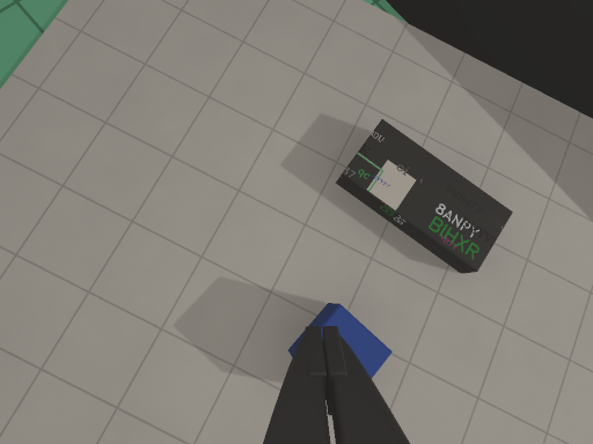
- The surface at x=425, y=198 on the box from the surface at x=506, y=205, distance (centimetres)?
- About 7.2 cm.
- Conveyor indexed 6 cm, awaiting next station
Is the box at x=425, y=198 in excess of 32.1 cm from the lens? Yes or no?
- No
